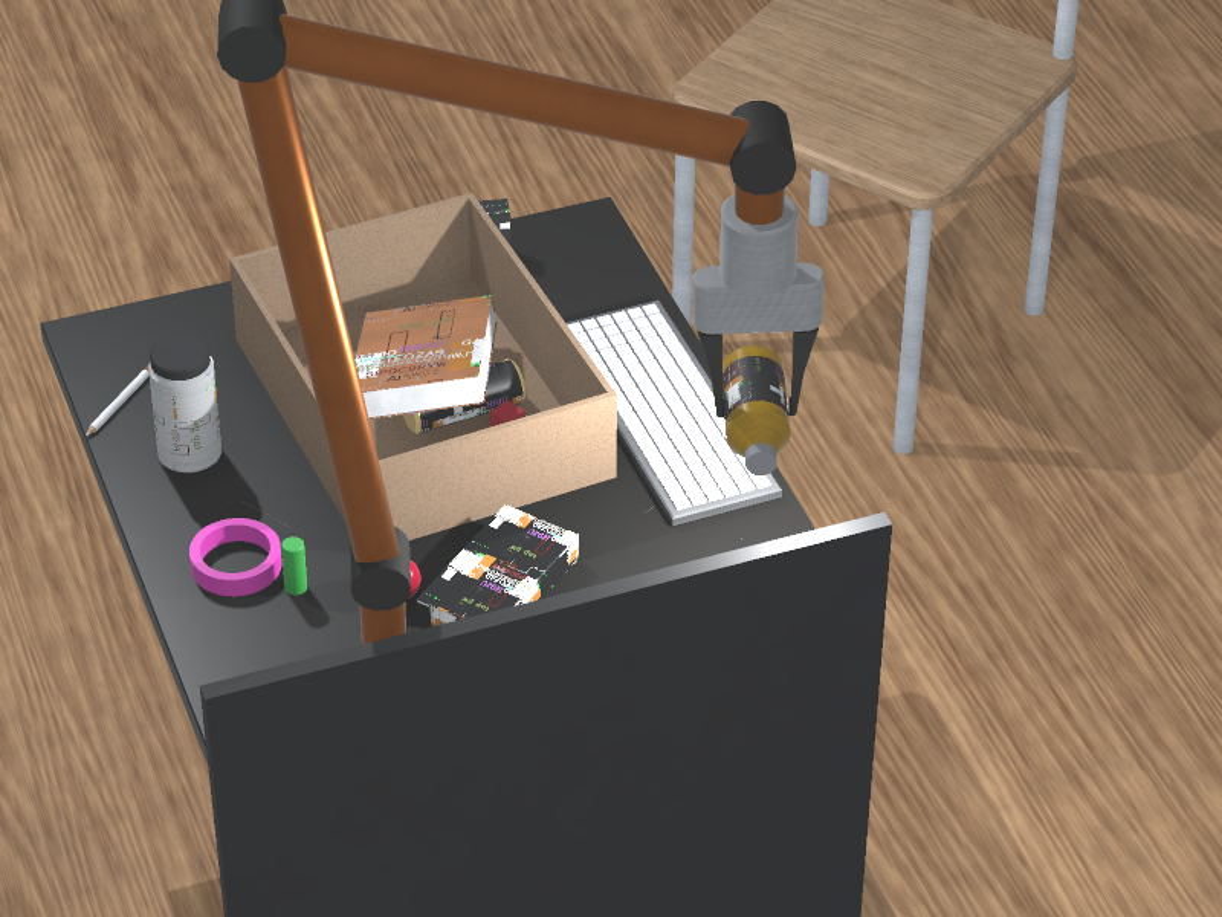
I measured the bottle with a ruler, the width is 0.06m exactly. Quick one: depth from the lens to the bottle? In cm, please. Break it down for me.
True span = 6.0 cm (as stated)
Edges: (725, 413), (787, 407)
Span in pixels = √((787 - 725)² + (413 - 407)²) = 62 px
Focal length ≈ 3390 px
Distance from the camera = focal length · true span / span in pixels = 3390 · 6.0 / 62 = 328.1 cm
